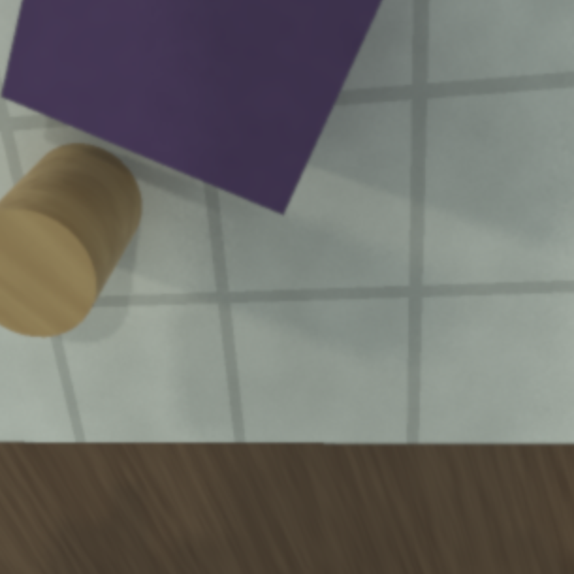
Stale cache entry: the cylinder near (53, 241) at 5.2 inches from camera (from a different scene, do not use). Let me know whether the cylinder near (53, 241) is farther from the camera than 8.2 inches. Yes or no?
no
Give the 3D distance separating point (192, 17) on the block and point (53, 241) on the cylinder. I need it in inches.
2 inches
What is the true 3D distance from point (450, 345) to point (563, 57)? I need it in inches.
2.9 inches
